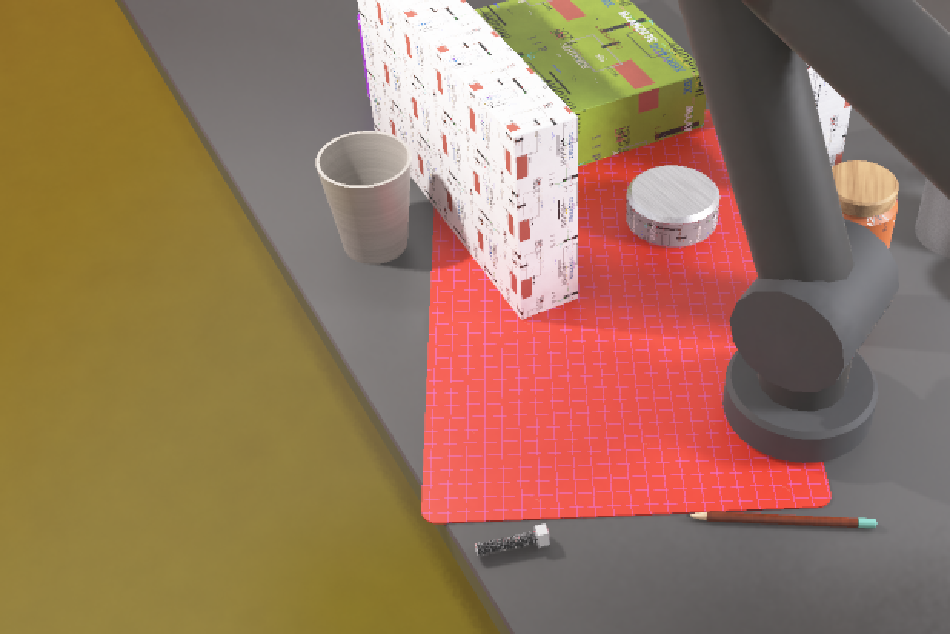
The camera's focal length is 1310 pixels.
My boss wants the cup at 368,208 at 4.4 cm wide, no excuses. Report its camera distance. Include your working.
True size ≈ 6.9 cm
Opposite edges: (328, 197), (409, 197)
Size in pixels = 409 - 328 = 81 px
Distance from the camera = focal length · true size / size in pixels = 1310 · 6.9 / 81 = 111.6 cm
